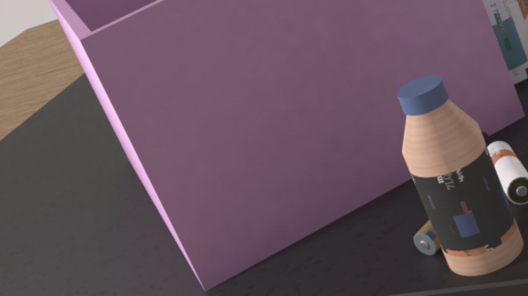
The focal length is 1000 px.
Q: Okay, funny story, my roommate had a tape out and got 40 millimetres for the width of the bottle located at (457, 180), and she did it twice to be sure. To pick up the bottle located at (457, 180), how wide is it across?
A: 40 millimetres
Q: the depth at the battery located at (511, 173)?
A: about 554 millimetres
